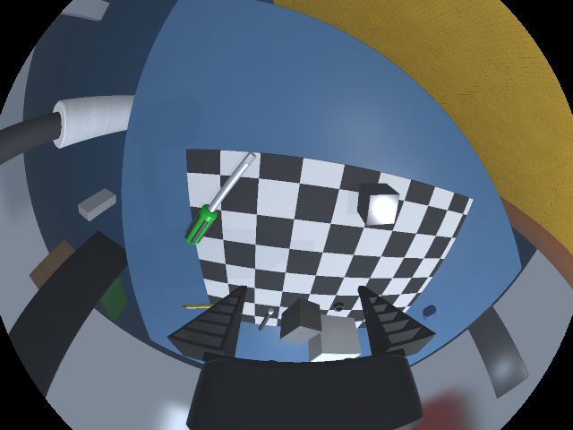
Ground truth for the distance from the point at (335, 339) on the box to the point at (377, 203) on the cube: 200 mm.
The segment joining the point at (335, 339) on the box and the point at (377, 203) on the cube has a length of 200 mm.
